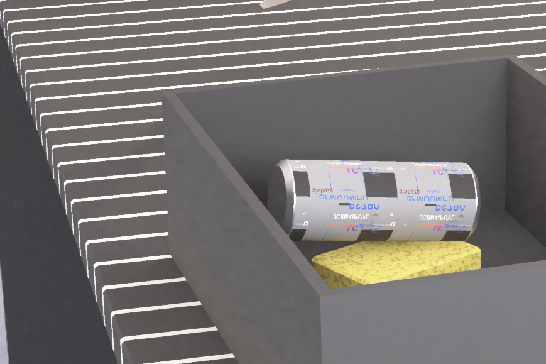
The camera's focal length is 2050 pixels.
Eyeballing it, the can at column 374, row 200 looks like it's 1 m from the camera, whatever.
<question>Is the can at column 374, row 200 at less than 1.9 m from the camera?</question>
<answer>yes</answer>
